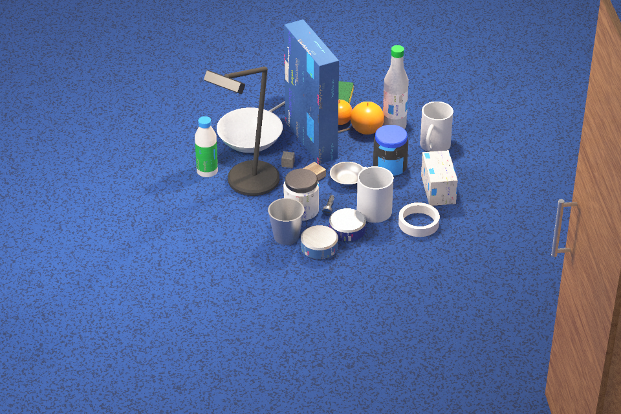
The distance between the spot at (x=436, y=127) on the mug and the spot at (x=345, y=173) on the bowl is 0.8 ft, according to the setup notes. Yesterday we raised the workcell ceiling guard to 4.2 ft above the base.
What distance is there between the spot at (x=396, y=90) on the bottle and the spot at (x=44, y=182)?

Approximately 2.9 ft

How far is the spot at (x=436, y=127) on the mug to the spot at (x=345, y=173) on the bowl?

0.8 ft

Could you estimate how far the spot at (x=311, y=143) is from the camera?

Approximately 12.5 ft

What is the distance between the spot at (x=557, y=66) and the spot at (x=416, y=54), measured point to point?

Approximately 1.2 ft

